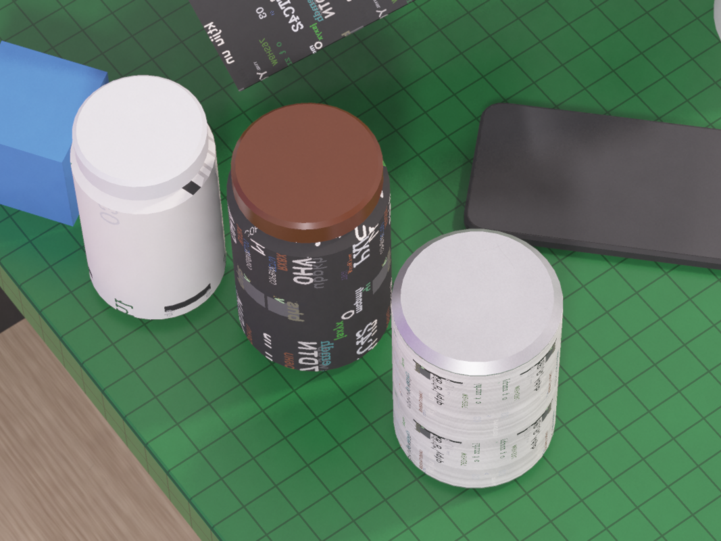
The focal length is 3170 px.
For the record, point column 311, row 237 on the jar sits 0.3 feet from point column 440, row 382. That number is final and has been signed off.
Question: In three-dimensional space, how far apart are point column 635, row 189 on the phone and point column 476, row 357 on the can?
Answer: Around 0.7 feet

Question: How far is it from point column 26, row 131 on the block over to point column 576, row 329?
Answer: Around 1 foot

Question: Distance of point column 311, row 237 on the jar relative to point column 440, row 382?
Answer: 0.3 feet

